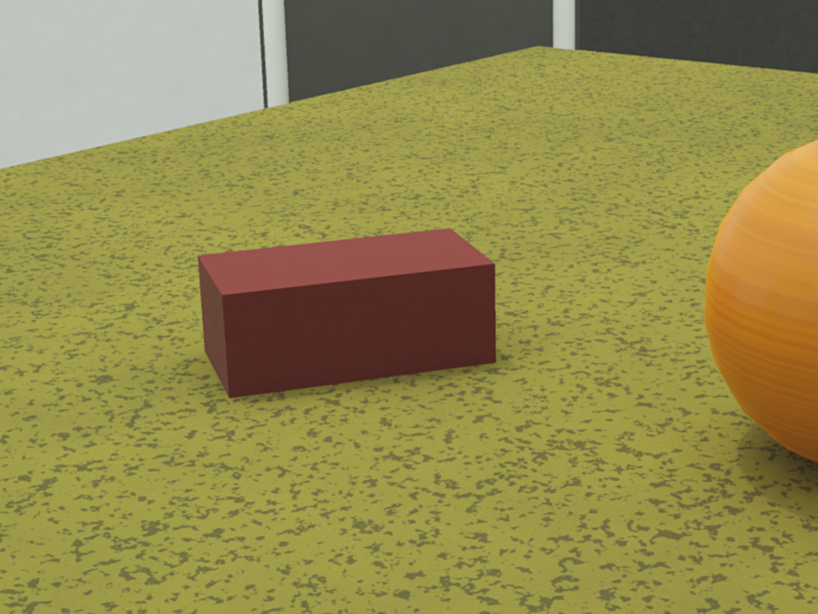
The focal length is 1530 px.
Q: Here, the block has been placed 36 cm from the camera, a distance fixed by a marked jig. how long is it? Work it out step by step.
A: Distance = 36.0 cm, as given
Edges: (203, 327), (495, 296)
Span in the image = sqrt((495 - 203)^2 + (327 - 296)^2) = 294 px
Actual span = distance * span in the image / focal length = 36.0 * 294 / 1530 = 6.9 cm
